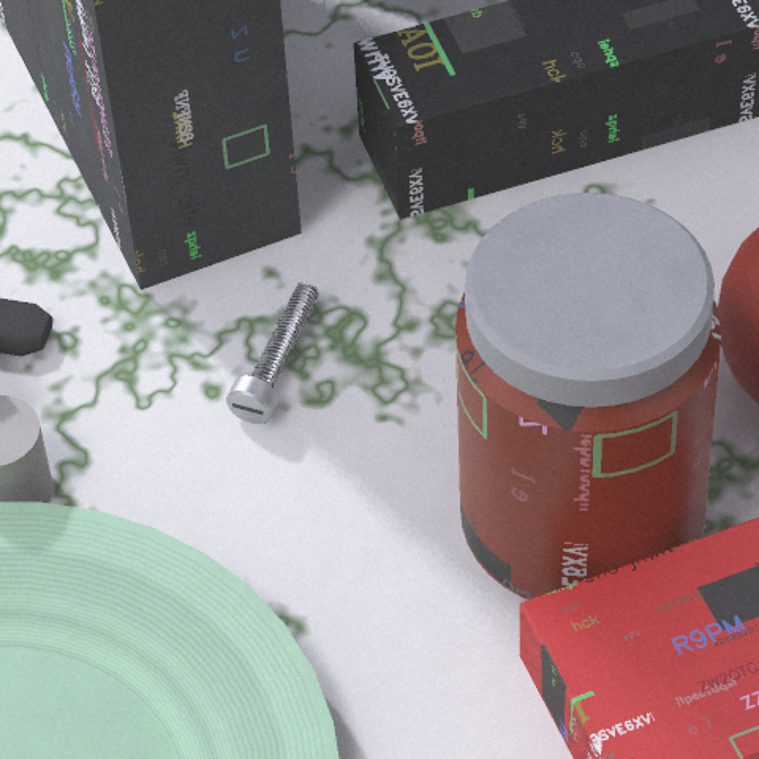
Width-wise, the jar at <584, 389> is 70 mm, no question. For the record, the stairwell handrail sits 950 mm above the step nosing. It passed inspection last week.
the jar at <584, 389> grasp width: 70 mm.
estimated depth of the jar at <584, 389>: 718 mm.
